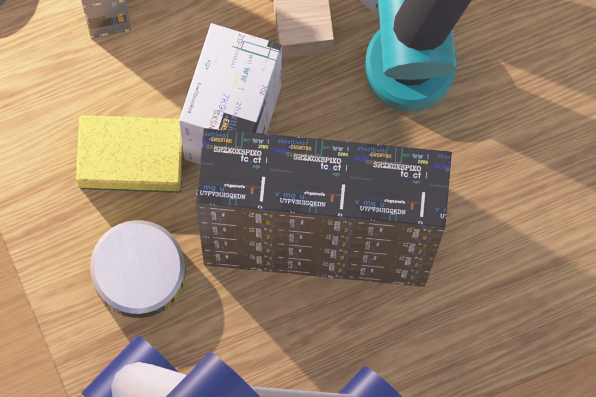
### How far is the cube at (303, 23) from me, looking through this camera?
248 centimeters or so.

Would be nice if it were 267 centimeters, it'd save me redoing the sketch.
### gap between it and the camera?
I'd estimate 248 centimeters.

